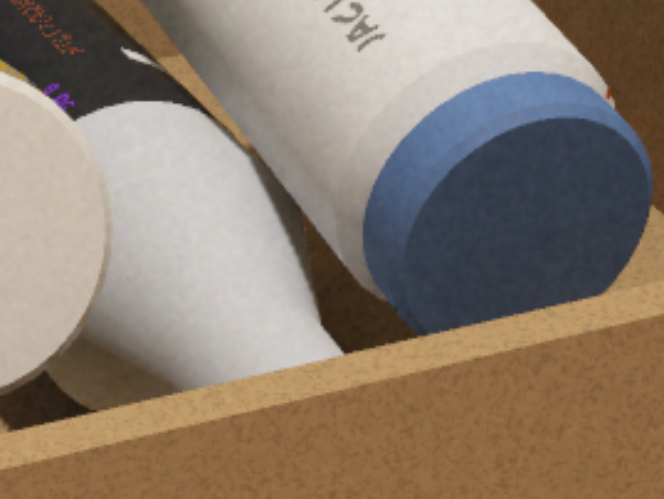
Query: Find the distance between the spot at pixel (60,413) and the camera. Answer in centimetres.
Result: around 75.3 cm
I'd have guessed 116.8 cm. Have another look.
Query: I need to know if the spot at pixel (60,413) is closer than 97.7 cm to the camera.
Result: yes
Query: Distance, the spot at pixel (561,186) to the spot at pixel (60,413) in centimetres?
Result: around 12.3 cm
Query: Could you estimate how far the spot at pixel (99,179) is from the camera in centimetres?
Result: around 63.5 cm
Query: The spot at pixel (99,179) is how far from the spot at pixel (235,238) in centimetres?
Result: around 7.8 cm
